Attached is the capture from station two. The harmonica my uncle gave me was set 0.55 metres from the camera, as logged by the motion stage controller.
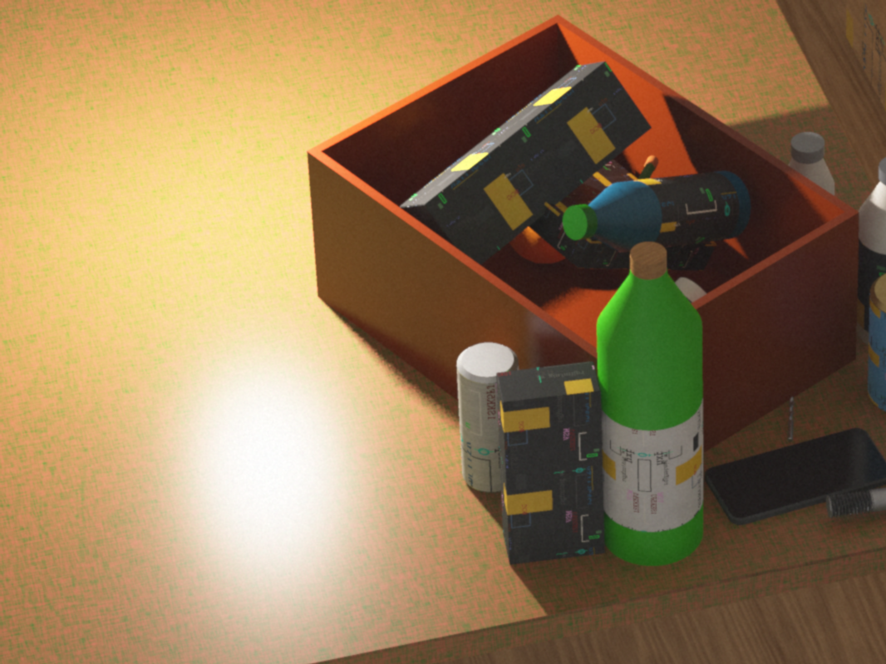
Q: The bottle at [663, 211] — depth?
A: About 4.14 metres
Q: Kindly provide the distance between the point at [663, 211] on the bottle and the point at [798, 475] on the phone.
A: About 0.26 metres
